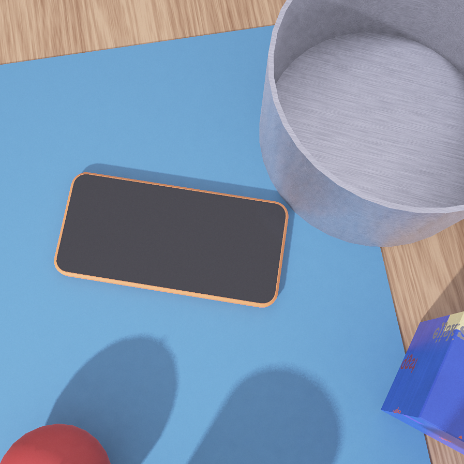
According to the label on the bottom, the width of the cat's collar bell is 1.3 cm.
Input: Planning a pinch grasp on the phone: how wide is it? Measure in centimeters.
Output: 7.2
